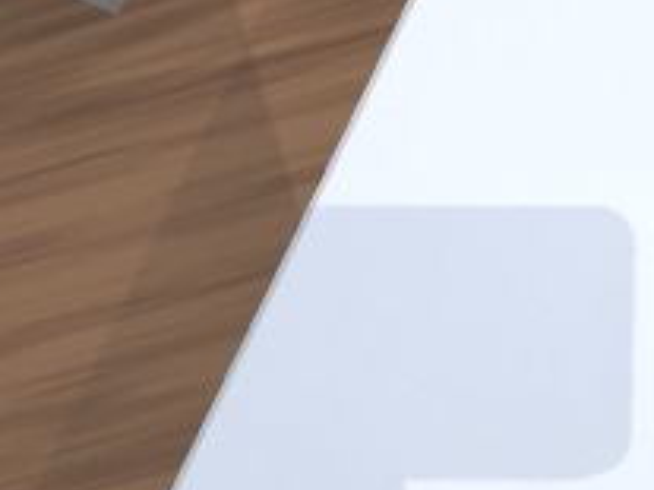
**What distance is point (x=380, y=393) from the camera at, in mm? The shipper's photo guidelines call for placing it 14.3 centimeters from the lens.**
117

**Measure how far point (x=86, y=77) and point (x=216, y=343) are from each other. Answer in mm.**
53

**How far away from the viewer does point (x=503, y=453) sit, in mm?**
115

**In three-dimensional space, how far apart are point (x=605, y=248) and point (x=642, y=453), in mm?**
22

